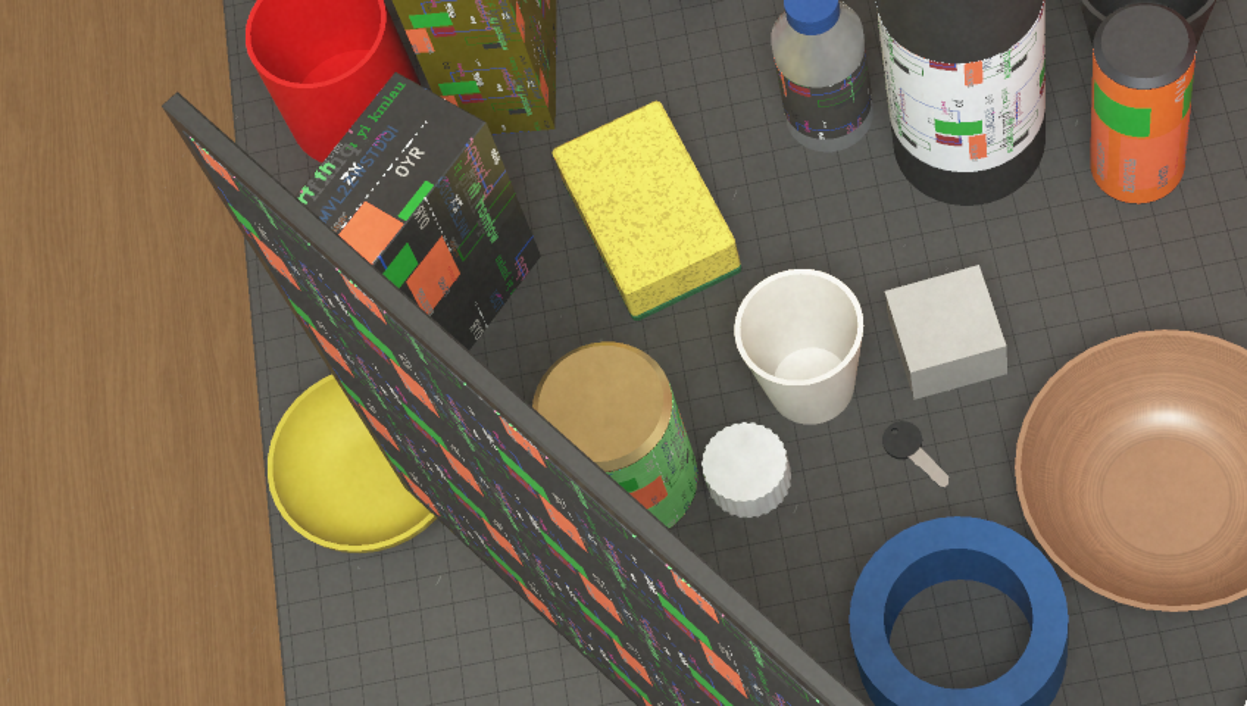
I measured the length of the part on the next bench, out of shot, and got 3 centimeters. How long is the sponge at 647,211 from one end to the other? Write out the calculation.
Distance ≈ 141.6 cm
Edges: (606, 124), (690, 294)
Apparent span = √((690 - 606)² + (294 - 124)²) = 190 px
Focal length ≈ 2460 px
True span = distance × apparent span / focal length = 141.6 × 190 / 2460 = 10.9 cm
